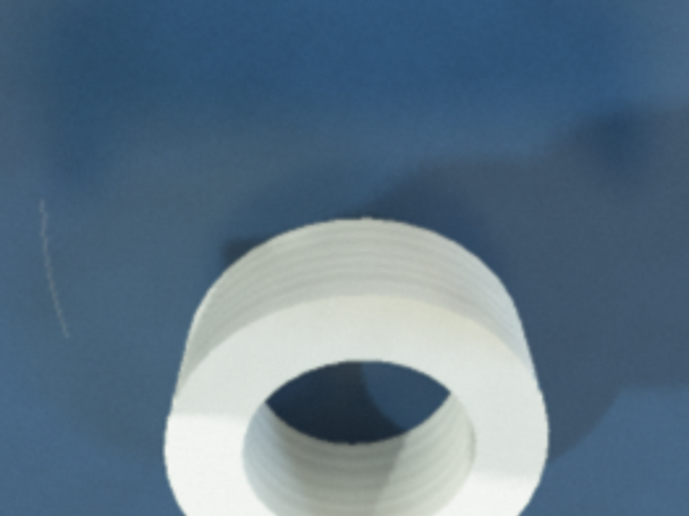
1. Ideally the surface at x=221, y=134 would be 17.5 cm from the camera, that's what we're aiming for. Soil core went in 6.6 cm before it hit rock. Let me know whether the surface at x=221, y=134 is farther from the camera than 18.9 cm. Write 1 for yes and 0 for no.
0
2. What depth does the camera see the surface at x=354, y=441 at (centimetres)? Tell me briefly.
Looks like 15.8 cm.
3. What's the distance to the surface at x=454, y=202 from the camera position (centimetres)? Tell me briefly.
13.5 cm.
